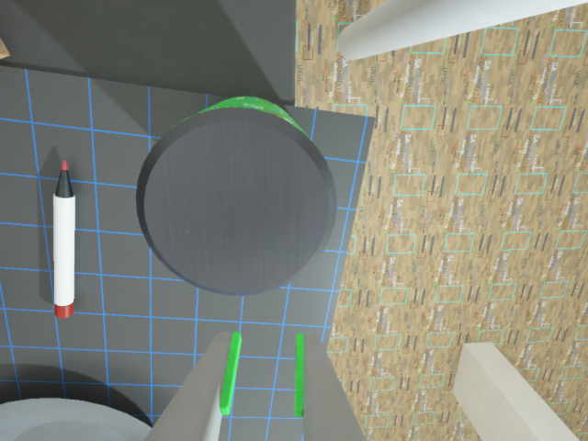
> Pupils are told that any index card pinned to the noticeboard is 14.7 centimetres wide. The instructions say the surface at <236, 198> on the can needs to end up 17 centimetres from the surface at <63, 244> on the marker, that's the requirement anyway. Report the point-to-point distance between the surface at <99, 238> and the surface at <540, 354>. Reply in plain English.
They're about 182.3 centimetres apart.
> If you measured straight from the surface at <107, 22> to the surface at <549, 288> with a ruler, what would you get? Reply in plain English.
I get 166.6 centimetres.
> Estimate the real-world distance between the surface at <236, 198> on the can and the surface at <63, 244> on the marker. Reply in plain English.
Close to 16.7 centimetres.
